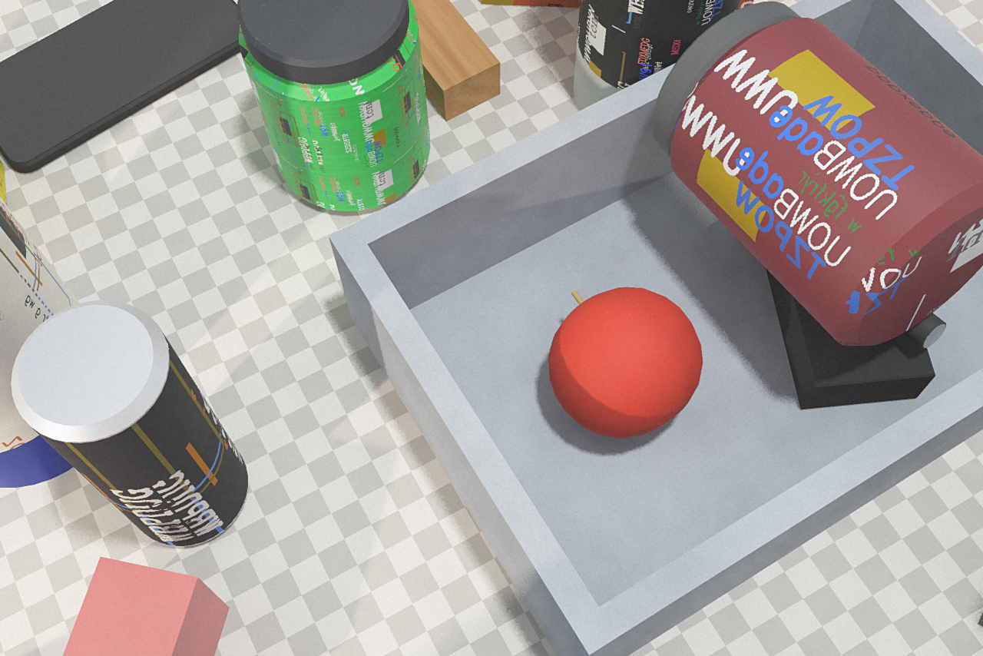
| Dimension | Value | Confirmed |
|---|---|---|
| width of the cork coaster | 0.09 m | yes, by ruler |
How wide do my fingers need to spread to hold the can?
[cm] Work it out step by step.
Distance from the camera ≈ 38.2 cm
Edge pixels: (83, 476), (188, 371)
Apparent size = √((188 − 83)² + (476 − 371)²) = 148 px
Focal length ≈ 1070 px
Physical size = distance from the camera × apparent size ÷ focal length = 38.2 × 148 ÷ 1070 = 5.3 cm
